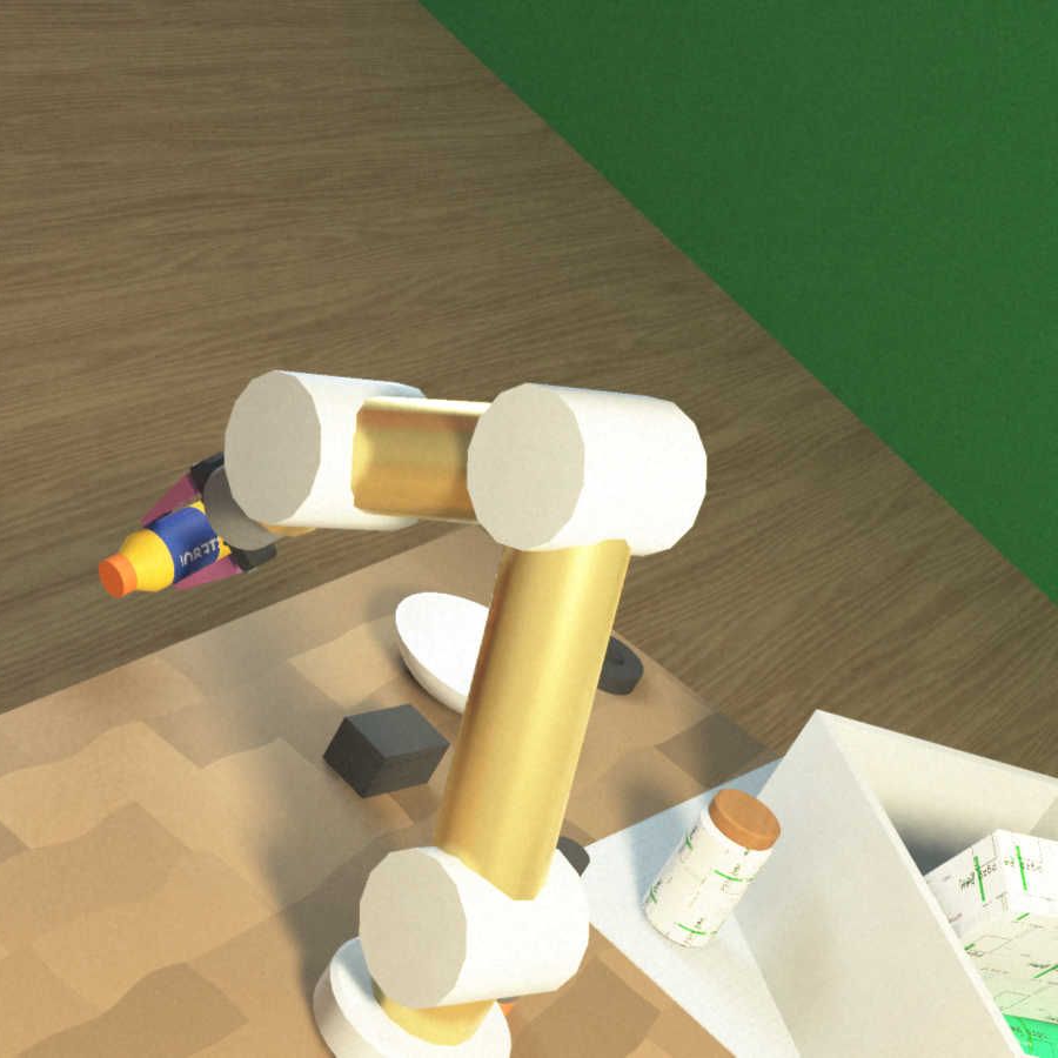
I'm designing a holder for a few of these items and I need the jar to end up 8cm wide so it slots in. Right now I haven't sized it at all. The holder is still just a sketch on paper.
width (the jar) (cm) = 6
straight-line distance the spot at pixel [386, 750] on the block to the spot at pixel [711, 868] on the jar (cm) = 26
